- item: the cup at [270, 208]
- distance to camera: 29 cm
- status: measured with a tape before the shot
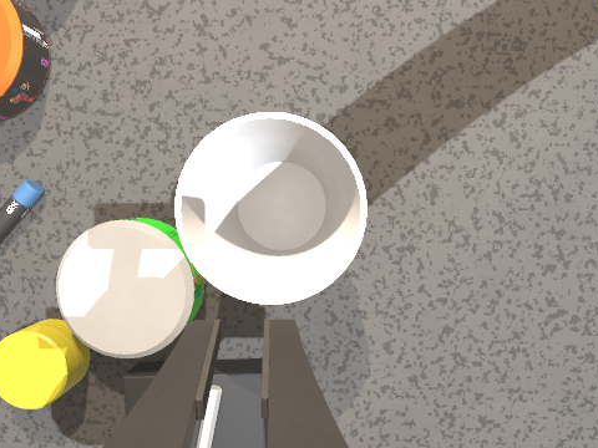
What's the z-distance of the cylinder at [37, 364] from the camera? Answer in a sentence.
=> The z-distance from the camera to the cylinder at [37, 364] is 27 cm.
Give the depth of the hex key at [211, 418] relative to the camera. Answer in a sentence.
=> The range from the camera to the hex key at [211, 418] is 27 cm.
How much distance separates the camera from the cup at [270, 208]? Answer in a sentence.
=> The z-distance from the camera to the cup at [270, 208] is 29 cm.
